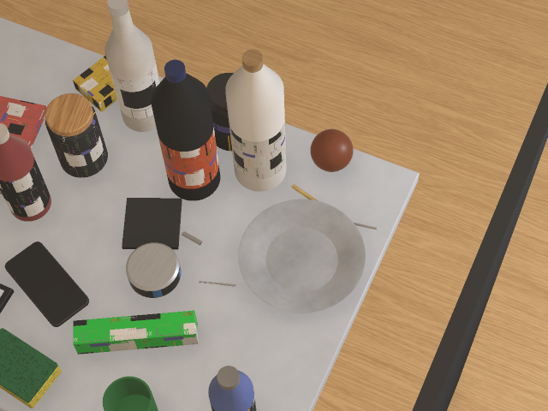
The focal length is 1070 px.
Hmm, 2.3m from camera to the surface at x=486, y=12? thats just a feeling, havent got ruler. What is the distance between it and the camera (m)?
3.04
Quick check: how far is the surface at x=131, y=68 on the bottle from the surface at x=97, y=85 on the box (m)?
0.2
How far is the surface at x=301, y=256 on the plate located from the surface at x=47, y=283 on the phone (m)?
0.41
